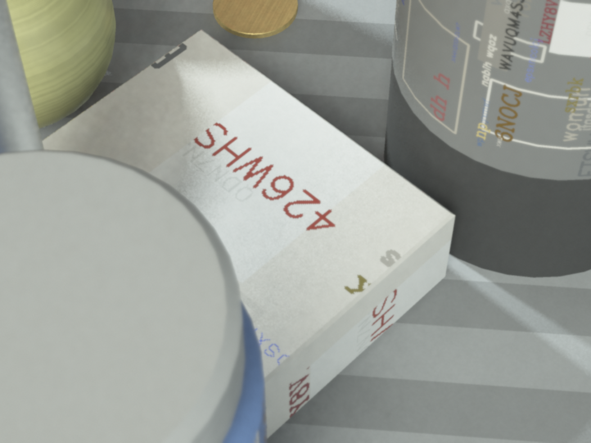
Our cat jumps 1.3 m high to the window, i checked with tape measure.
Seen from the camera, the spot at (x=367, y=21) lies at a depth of 0.38 m.
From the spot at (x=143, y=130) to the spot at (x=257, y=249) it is 0.05 m.
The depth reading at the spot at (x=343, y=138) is 0.32 m.
